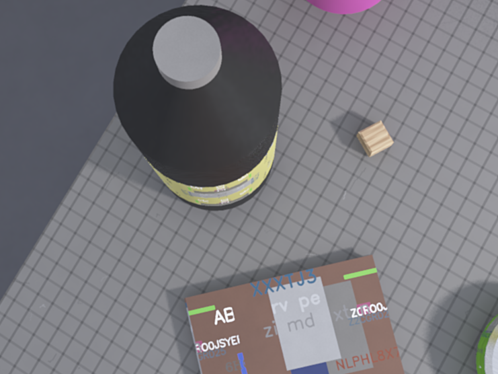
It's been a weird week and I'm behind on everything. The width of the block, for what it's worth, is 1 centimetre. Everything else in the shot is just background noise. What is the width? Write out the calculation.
Real span ≈ 1.0 cm (given)
Answer: 1.0 cm
